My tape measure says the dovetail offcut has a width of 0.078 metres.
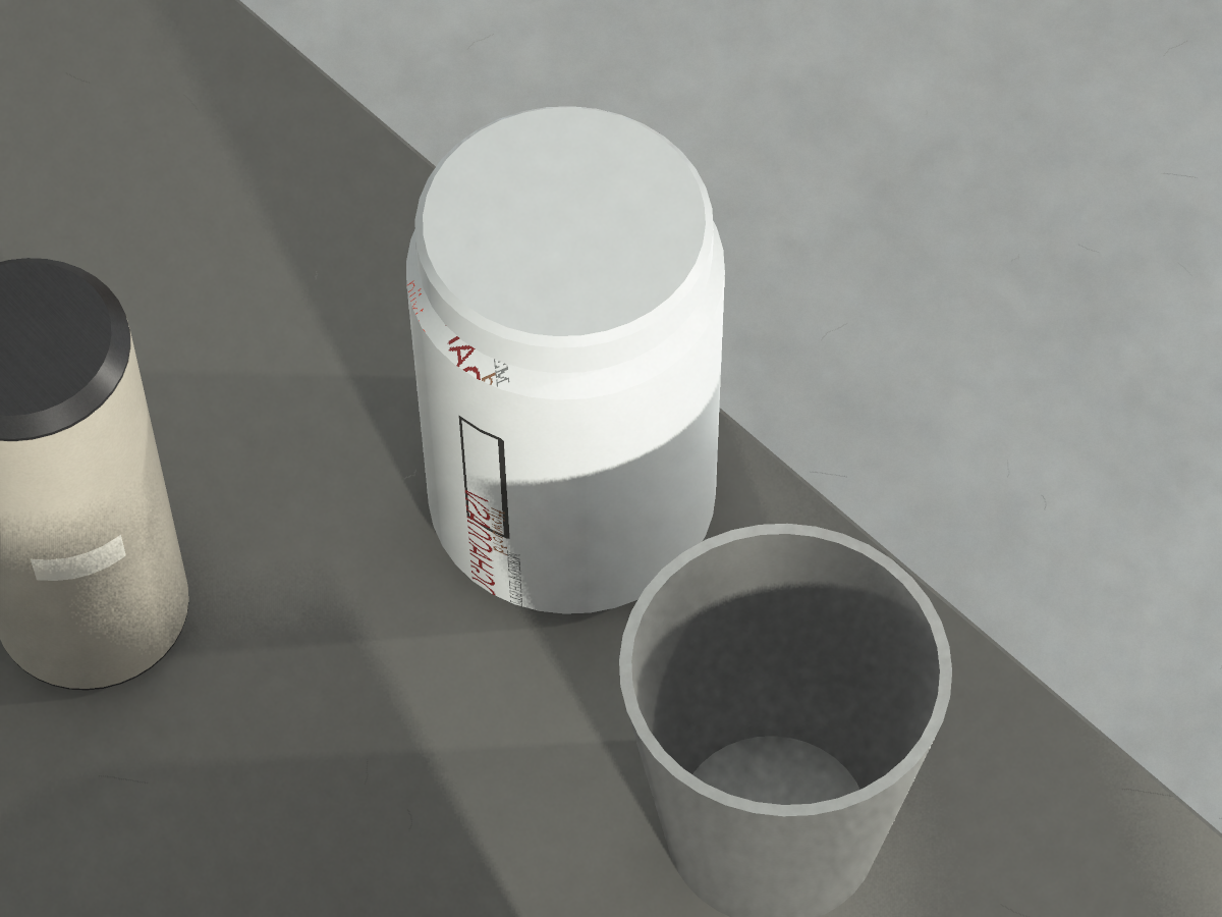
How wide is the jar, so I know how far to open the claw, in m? 0.078 m
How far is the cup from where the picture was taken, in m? 0.879 m
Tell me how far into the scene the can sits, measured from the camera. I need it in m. 0.814 m
